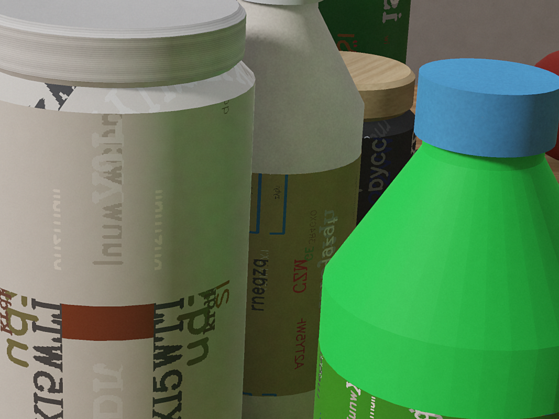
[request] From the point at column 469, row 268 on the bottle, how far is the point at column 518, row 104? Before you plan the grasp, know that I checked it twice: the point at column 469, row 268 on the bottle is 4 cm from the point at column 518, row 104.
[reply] 4 cm
